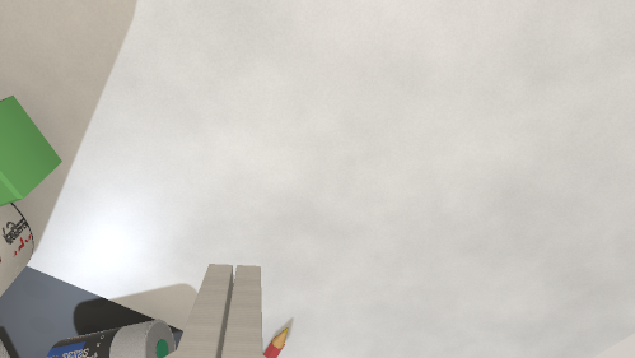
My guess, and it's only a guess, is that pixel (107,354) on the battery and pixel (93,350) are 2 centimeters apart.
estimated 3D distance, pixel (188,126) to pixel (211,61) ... 3 centimeters
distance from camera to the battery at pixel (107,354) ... 19.8 centimeters
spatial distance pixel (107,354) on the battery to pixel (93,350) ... 1 centimeter
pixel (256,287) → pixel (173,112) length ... 10.1 centimeters
